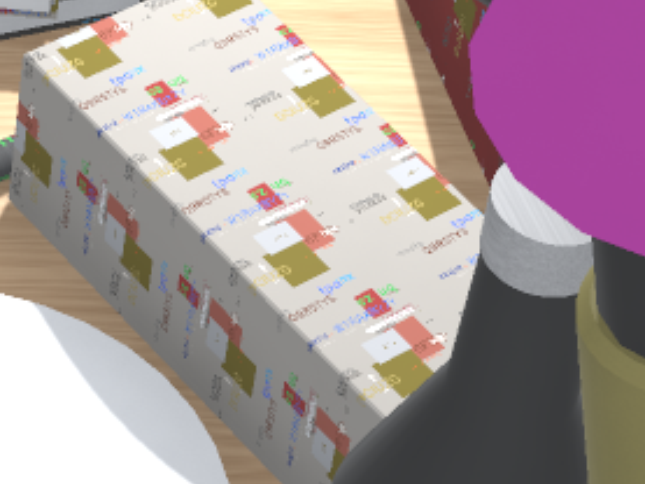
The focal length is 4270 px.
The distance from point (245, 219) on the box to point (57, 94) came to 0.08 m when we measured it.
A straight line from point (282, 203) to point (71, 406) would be 0.09 m long.
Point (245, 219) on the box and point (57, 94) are 0.08 m apart.
